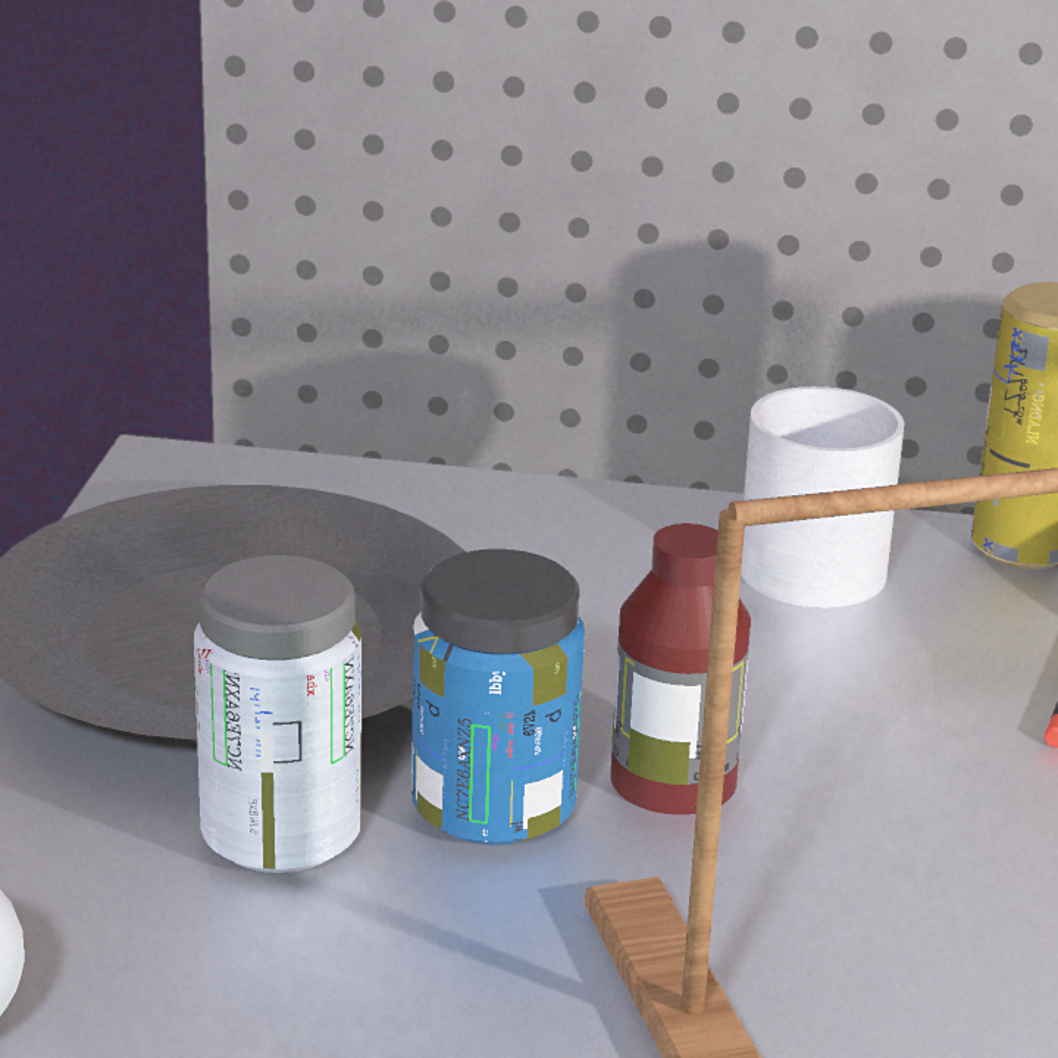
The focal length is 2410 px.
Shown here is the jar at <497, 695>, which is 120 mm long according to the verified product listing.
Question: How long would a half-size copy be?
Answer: 60 mm

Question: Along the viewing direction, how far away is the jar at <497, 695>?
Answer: 948 mm

